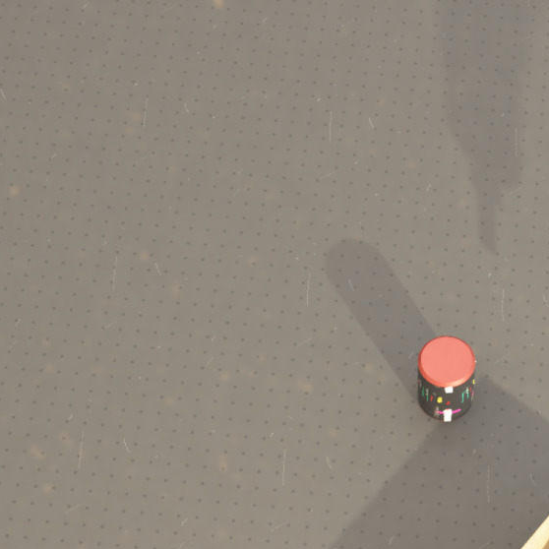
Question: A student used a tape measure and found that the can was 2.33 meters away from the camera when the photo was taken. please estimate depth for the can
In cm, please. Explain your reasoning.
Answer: Distance ~ 233.0 cm (as stated)
So the depth is 233.0 cm.
